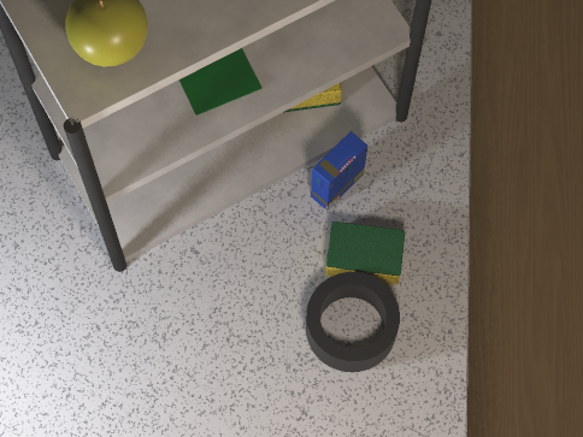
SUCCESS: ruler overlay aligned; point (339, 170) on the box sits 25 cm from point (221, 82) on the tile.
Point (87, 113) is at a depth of 162 cm.
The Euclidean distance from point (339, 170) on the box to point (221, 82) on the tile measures 25 cm.
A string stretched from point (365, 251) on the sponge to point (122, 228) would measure 40 cm.
